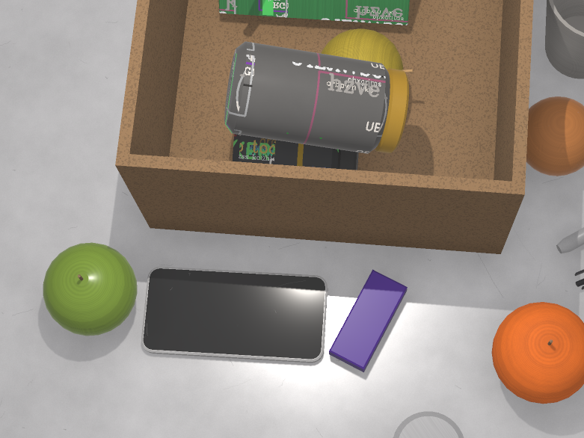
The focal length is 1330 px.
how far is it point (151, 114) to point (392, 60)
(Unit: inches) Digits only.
8
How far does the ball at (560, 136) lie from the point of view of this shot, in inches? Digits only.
42.7
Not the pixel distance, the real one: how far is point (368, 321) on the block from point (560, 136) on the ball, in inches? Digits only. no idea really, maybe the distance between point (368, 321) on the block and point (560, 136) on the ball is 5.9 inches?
8.6
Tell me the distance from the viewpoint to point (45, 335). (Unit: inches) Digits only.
44.3
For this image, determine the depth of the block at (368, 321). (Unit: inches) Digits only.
43.2
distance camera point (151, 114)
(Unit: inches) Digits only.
41.8
